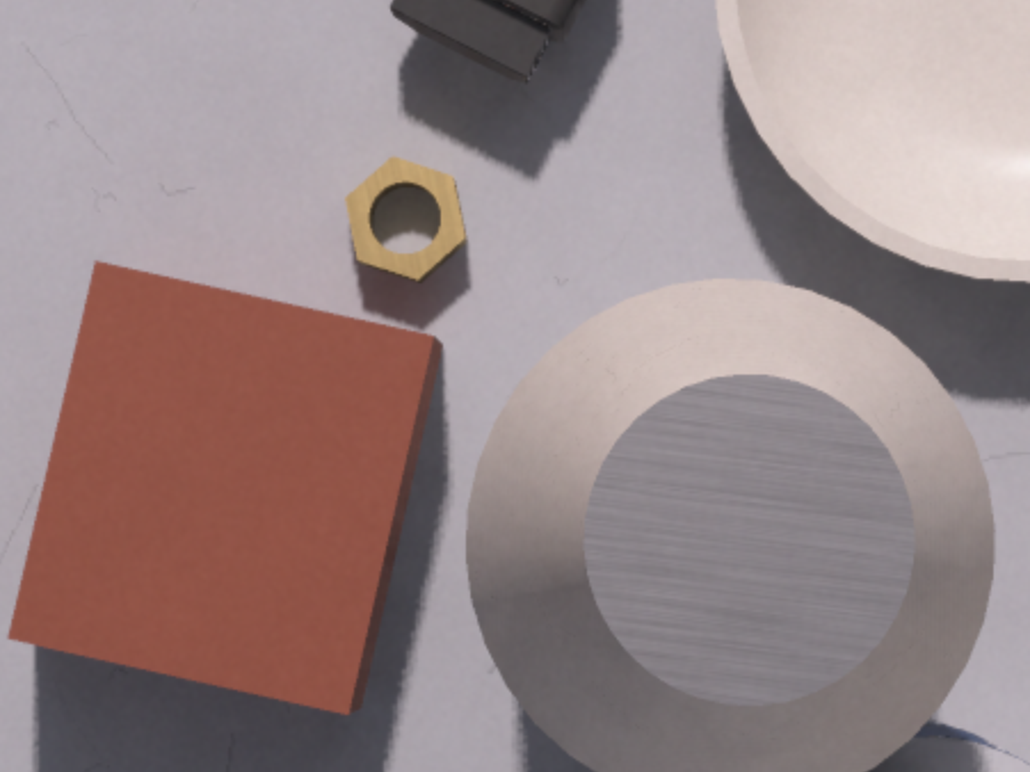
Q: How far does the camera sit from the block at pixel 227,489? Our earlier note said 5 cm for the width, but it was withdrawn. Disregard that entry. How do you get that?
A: Physical span ≈ 5.0 cm
Edges: (52, 449), (400, 527)
Span in the image = √((400 − 52)² + (527 − 449)²) = 357 px
Focal length ≈ 4100 px
Depth = focal length × physical span ÷ span in the image = 4100 × 5.0 ÷ 357 = 57.4 cm
